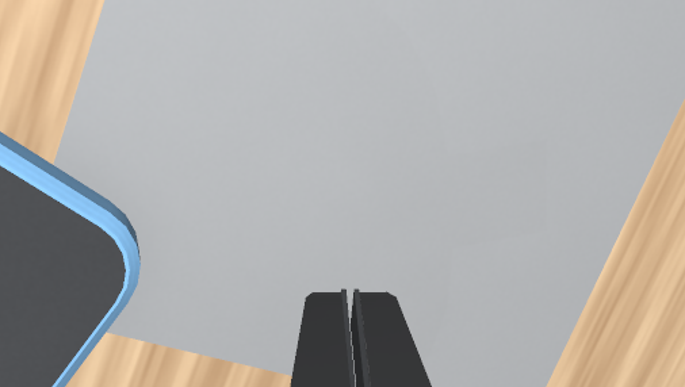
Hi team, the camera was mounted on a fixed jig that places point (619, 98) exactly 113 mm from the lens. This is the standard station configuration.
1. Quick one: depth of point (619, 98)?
113 mm
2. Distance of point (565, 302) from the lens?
~121 mm
